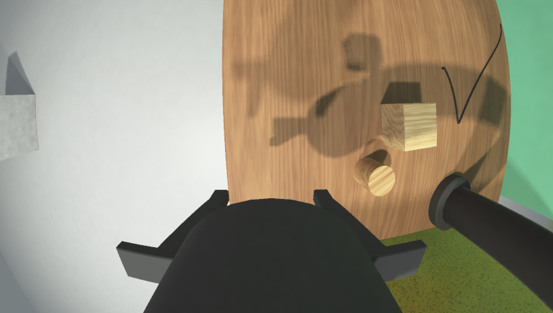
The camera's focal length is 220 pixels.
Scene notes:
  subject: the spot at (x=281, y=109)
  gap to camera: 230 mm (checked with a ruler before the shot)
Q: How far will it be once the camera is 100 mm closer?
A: 130 mm
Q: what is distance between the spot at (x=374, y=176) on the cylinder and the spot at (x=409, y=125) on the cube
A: 65 mm
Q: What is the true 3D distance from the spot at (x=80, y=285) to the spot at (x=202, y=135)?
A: 1963 mm
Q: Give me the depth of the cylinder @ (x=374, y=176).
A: 207 mm
